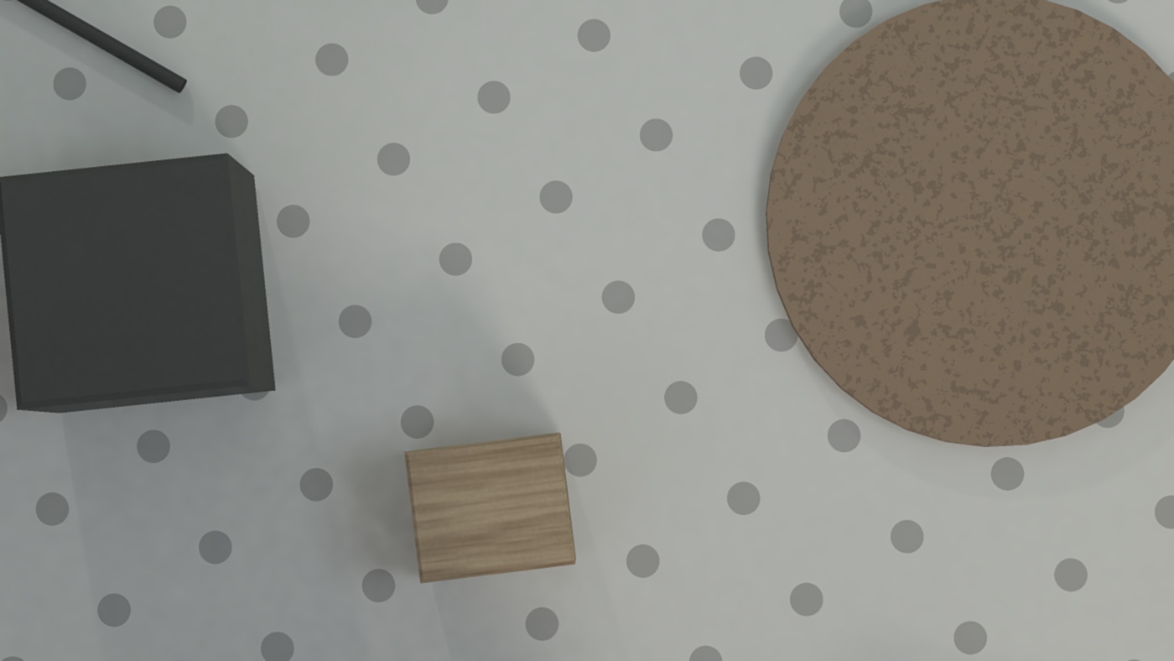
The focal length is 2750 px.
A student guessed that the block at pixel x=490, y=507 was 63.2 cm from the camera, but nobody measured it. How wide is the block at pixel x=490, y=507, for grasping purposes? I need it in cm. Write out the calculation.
Depth: about 49.7 cm
Edges: (412, 517), (568, 498)
Size in pixels = sqrt((568 - 412)^2 + (517 - 498)^2) = 157 px
Real size = depth * size in pixels / focal length = 49.7 * 157 / 2750 = 2.8 cm
